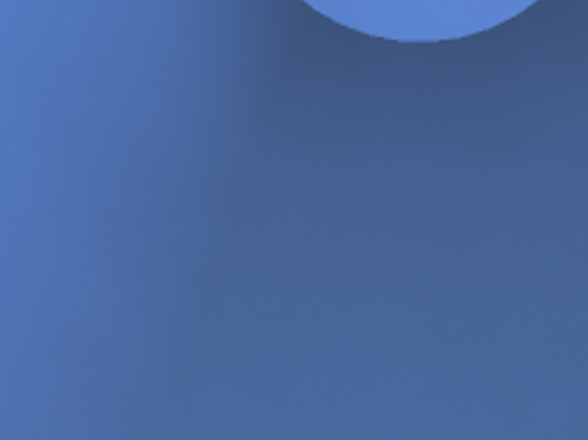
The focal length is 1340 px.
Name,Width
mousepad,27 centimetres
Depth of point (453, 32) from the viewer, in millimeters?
181
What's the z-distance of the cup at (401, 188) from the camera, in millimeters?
154
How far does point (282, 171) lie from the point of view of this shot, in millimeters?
151
